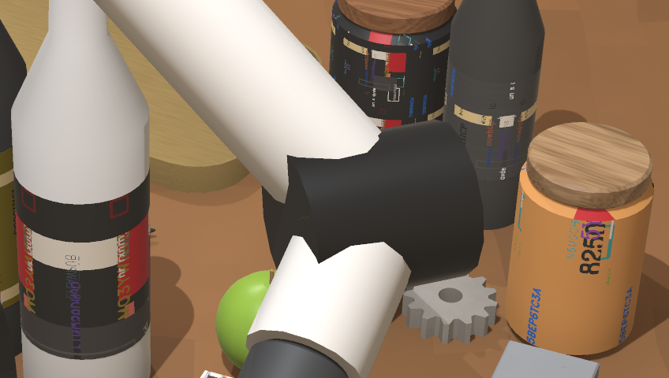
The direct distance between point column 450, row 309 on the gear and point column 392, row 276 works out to 529 mm.
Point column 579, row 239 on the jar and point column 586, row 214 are 17 mm apart.
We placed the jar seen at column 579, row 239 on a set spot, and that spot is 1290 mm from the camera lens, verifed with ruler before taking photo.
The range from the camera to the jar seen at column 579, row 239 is 1290 mm.
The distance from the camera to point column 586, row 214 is 1283 mm.
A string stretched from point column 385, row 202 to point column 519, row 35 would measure 562 mm.
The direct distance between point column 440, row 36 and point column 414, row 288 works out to 172 mm.
